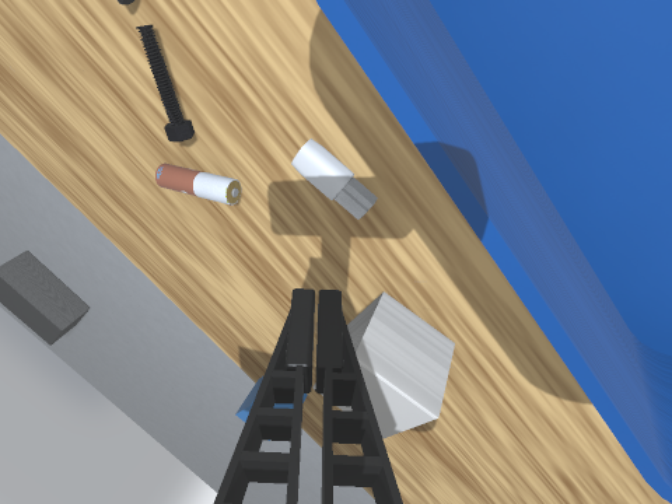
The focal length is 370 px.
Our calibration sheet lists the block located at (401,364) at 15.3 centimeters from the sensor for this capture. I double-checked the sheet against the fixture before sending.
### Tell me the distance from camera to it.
Depth: 15.3 centimeters.

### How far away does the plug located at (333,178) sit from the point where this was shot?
13.6 centimeters.

